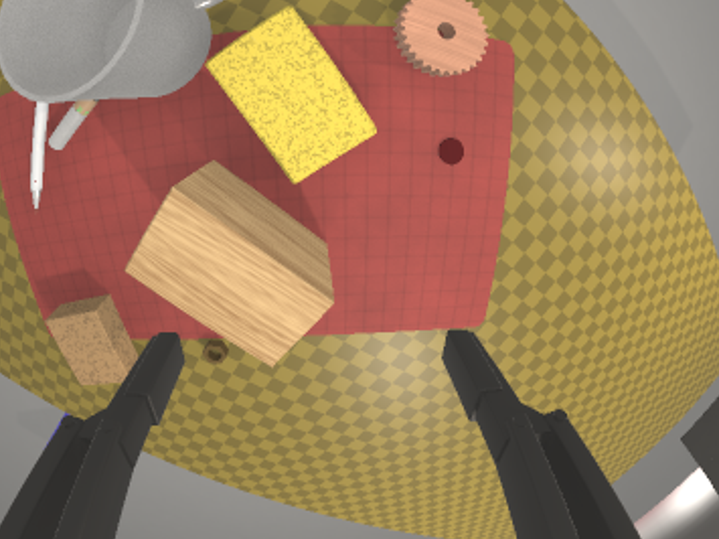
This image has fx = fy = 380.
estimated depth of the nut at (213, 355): 307 millimetres
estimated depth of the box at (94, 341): 256 millimetres
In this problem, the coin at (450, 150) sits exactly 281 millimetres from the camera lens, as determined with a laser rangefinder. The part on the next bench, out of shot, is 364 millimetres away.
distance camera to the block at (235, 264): 197 millimetres
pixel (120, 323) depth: 303 millimetres
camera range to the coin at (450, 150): 281 millimetres
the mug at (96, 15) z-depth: 173 millimetres
